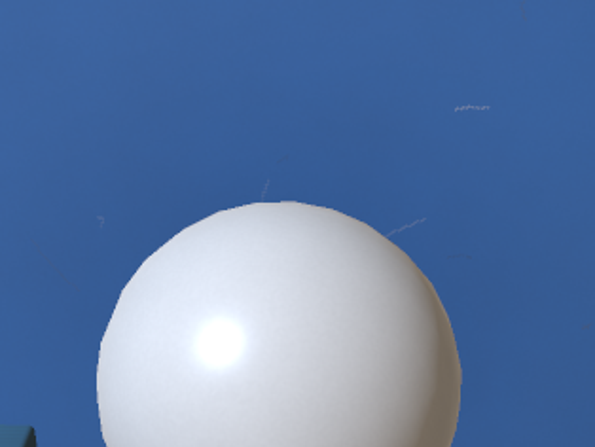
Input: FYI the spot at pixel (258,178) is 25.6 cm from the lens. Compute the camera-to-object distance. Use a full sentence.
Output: The spot at pixel (258,178) has a depth from the camera of 25.6 cm.
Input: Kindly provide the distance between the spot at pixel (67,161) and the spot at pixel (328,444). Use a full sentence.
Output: In the real scene, the spot at pixel (67,161) and the spot at pixel (328,444) are separated by 11.4 cm, point to point.
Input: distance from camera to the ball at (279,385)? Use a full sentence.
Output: Relative to the camera, the ball at (279,385) sits at a depth of 18.5 cm.
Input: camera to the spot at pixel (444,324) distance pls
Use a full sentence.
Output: The spot at pixel (444,324) is at a depth of 21.4 cm.
